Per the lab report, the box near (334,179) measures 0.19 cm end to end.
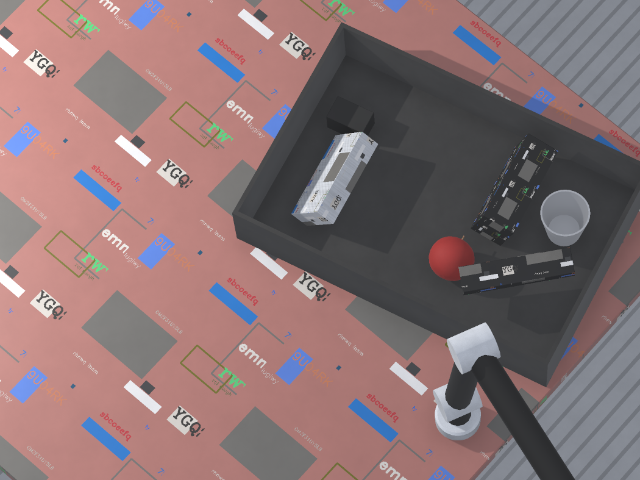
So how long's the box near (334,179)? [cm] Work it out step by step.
0.19 cm can't be right, so I'll go by the picture.
Depth ≈ 551.1 cm
Edges: (308, 225), (361, 132)
Apparent size = sqrt((361 - 308)^2 + (225 - 132)^2) = 107 px
Focal length ≈ 3190 px
True size = depth * apparent size / focal length = 551.1 * 107 / 3190 = 18.5 cm
